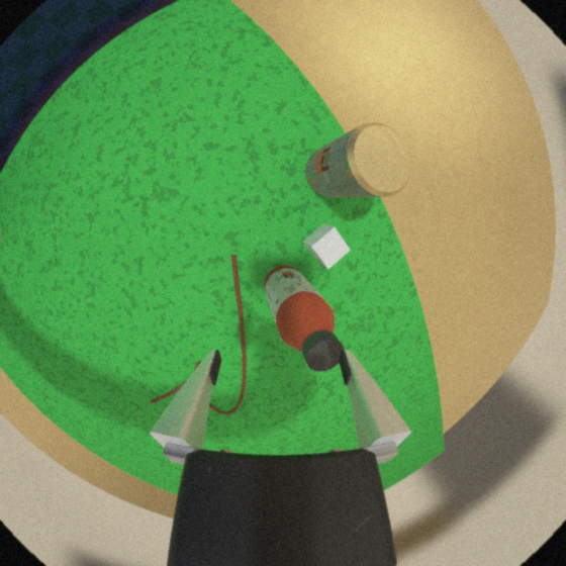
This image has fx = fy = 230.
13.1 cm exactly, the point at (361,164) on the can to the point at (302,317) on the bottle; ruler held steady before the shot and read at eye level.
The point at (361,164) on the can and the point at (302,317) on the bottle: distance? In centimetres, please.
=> 13.1
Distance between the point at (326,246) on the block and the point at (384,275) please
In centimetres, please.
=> 13.4
